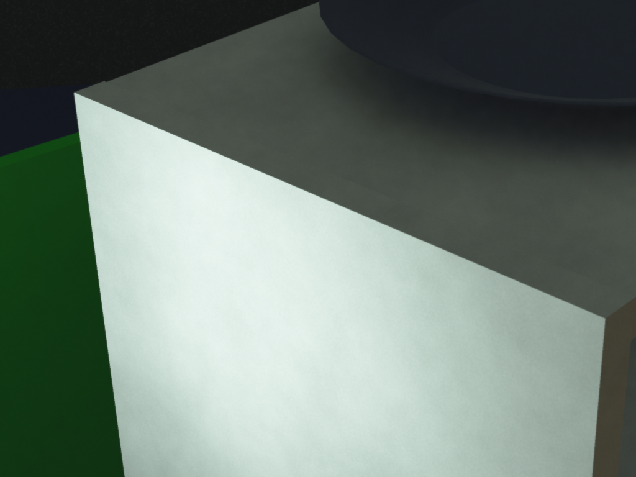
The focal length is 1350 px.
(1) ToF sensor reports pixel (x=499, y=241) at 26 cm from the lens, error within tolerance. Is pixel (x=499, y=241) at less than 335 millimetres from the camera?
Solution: yes
